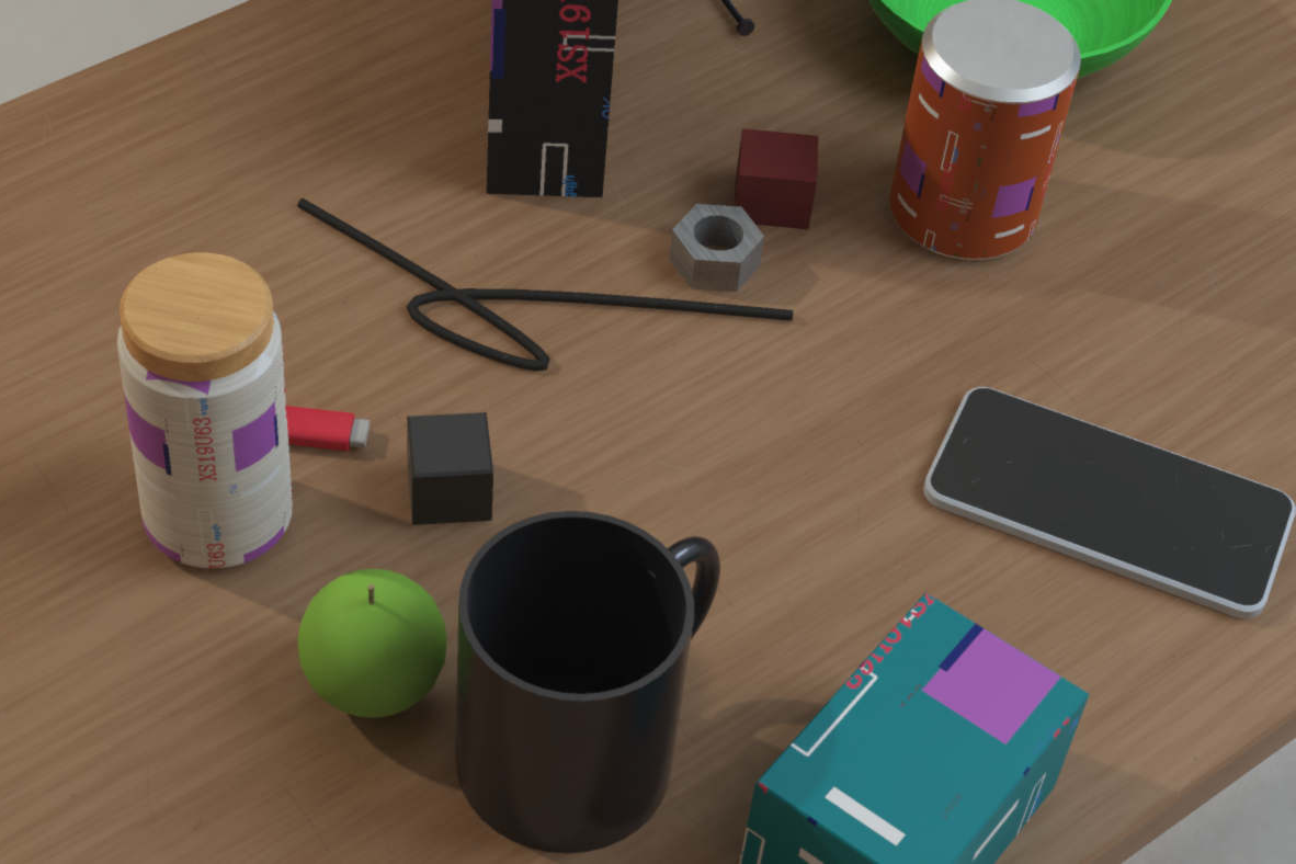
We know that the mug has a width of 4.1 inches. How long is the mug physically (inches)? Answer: 6.3 inches.
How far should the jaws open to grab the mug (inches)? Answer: 4.1 inches.
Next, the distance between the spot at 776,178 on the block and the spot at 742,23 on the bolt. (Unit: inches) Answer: 6.8 inches.
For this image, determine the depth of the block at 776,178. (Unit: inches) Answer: 53.3 inches.
